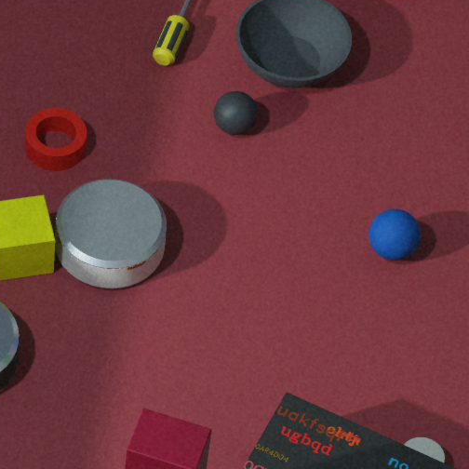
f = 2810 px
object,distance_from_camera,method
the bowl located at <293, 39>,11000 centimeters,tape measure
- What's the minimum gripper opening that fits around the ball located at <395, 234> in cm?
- Approx. 4 centimeters
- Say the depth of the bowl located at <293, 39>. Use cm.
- It looks closer to 230 centimeters, so I'd double-check that 11000 centimeters.
